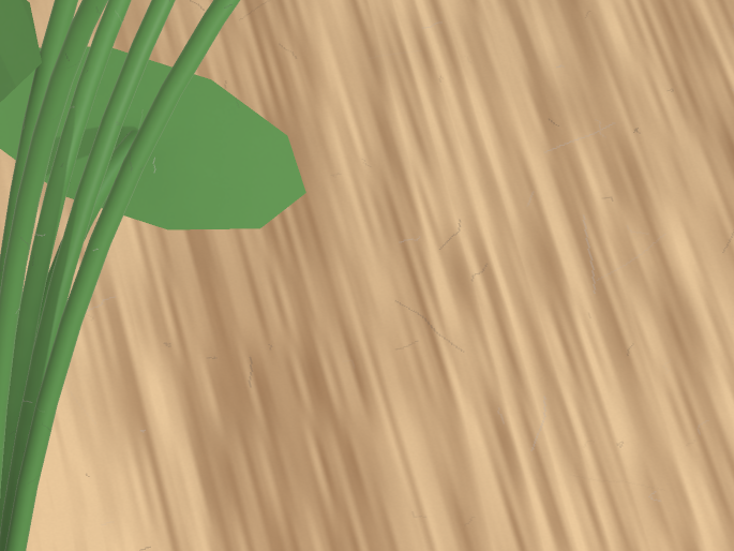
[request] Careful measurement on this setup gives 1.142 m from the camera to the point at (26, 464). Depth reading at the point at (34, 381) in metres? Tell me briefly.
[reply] Depth: 1.14 m.
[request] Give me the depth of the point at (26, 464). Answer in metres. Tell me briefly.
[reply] Based on your figure, 1.142 m.
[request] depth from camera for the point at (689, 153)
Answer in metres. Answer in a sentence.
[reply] The camera is 1.64 m from the point at (689, 153).
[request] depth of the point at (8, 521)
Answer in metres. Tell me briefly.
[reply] 1.16 m from the camera.
